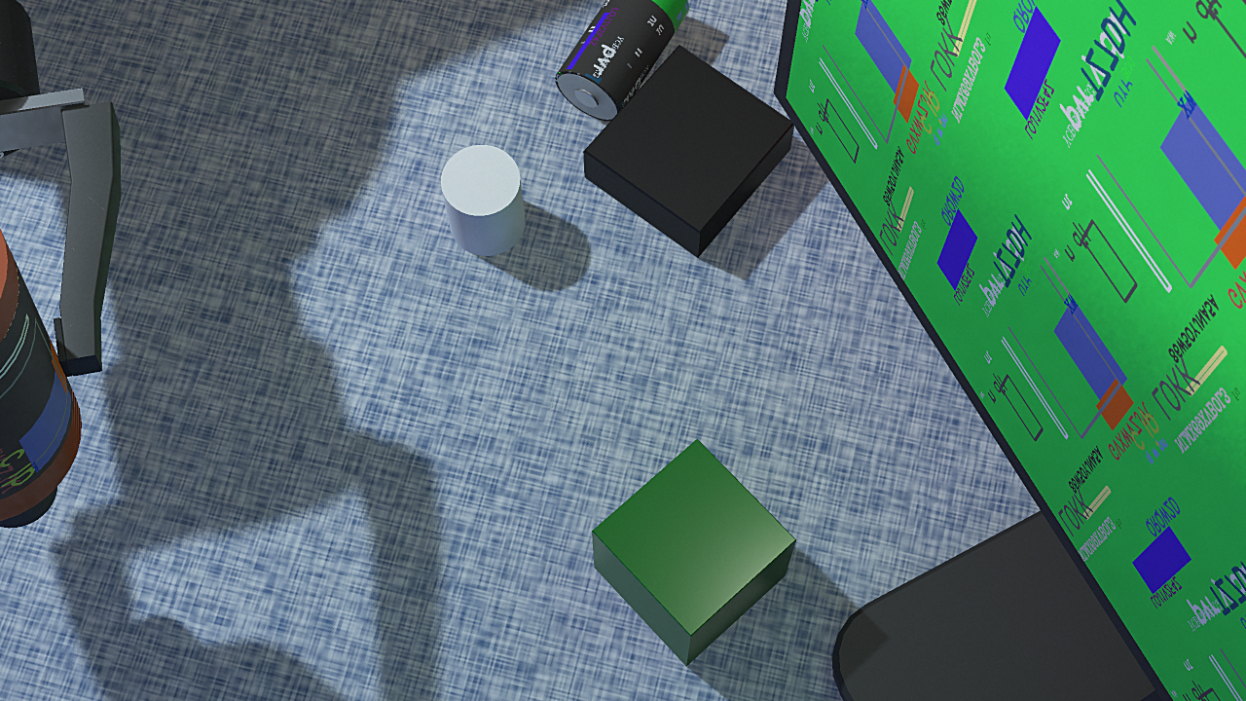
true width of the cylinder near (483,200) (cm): 3.2
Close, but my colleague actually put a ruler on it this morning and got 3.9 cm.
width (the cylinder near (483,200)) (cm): 3.9
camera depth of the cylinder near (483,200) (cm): 90.8
